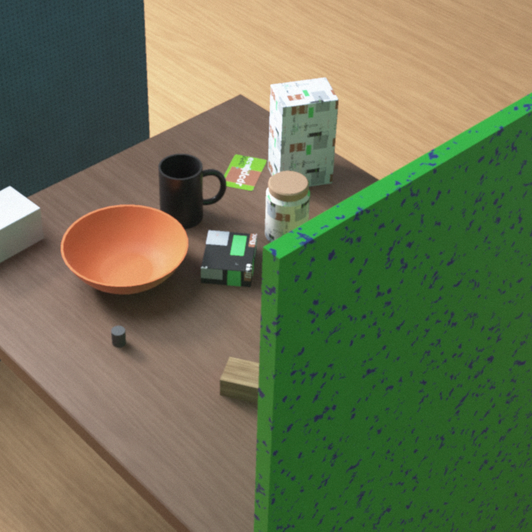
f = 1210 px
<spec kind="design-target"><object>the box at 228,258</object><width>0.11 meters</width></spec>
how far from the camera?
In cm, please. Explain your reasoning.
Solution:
Physical size ≈ 7.4 cm
Edges: (203, 256), (254, 260)
Size in pixels = √((254 - 203)² + (260 - 256)²) = 51 px
Depth = focal length × physical size / size in pixels = 1210 × 7.4 / 51 = 175.6 cm
